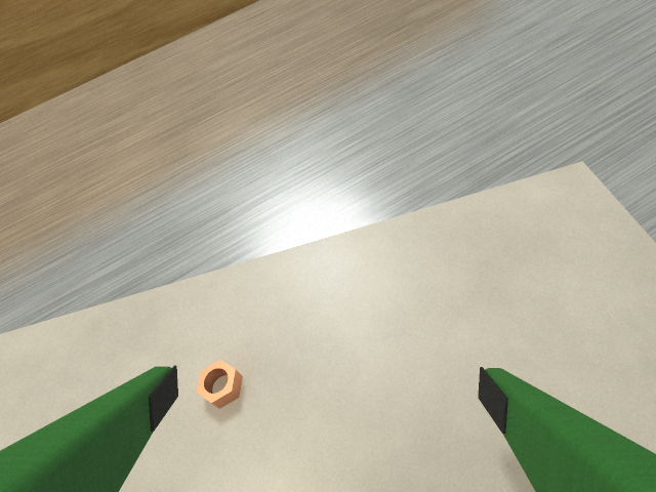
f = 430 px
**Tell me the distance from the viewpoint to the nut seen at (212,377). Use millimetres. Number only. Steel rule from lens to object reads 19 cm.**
190

